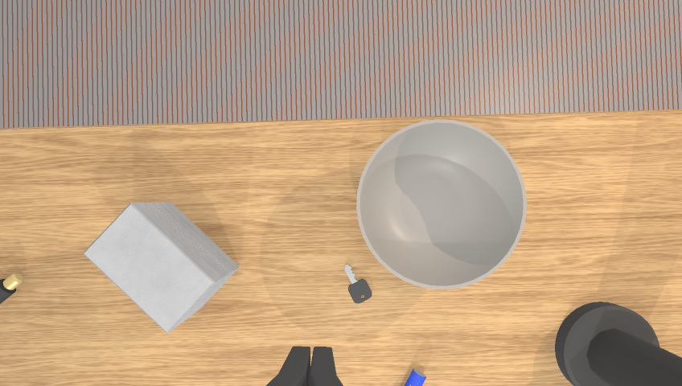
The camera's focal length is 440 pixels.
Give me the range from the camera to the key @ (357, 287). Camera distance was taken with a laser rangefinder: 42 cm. 42 cm
